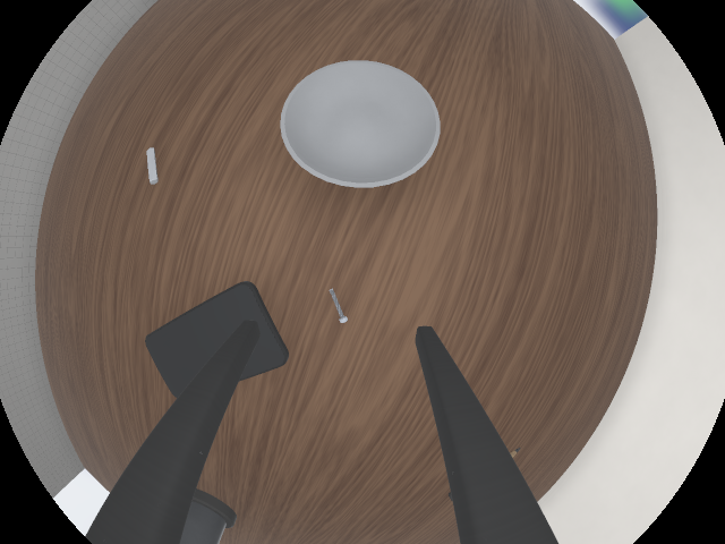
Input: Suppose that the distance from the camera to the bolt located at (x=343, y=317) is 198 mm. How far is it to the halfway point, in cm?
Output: 9.9 centimetres
